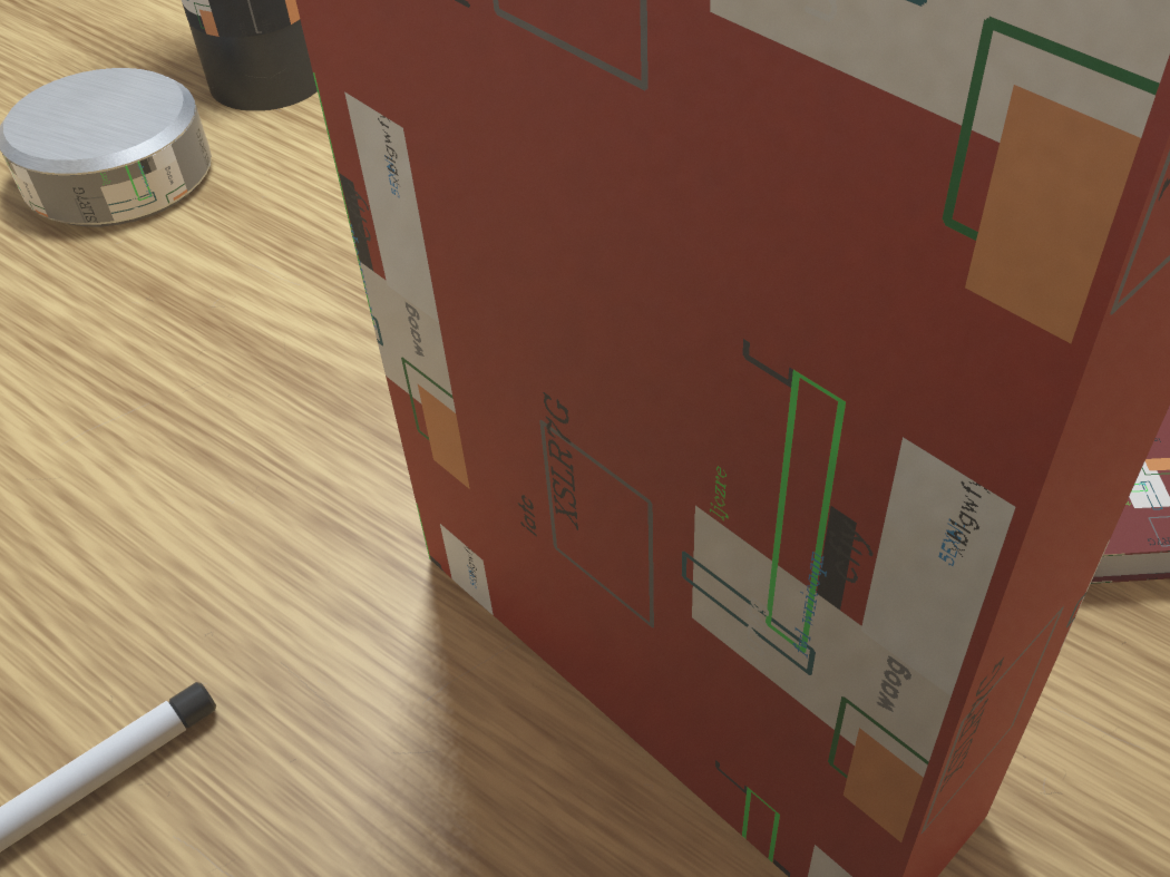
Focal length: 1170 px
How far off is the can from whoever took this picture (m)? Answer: 0.51 metres
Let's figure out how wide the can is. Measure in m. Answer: 0.082 metres
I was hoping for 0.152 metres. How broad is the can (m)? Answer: 0.082 metres
